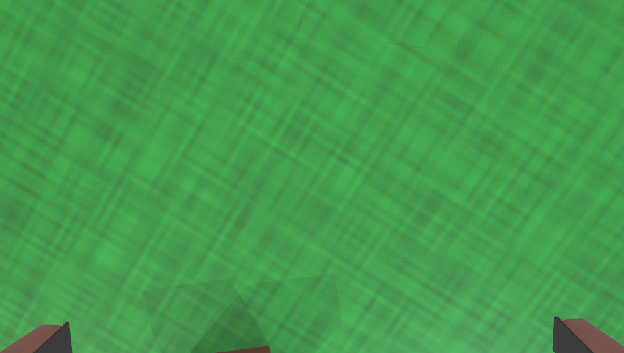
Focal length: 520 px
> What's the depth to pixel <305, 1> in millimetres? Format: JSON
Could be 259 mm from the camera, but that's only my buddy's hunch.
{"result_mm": 206}
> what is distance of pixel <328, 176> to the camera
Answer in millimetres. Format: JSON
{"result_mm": 217}
